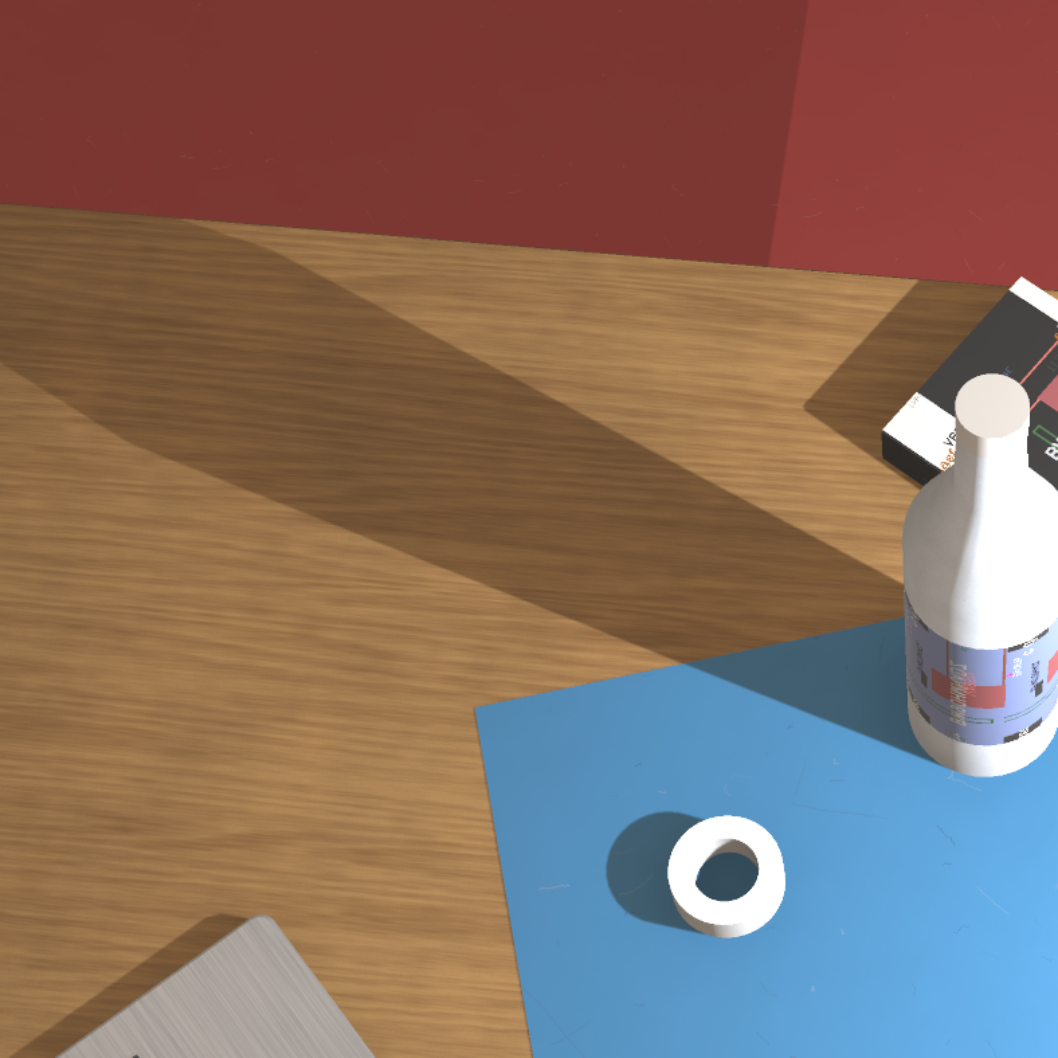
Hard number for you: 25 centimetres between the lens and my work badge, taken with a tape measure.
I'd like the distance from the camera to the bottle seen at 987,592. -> The bottle seen at 987,592 sits 117.6 centimetres from the camera.
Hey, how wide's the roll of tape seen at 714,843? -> Edge to edge, the roll of tape seen at 714,843 spans 5.4 centimetres.
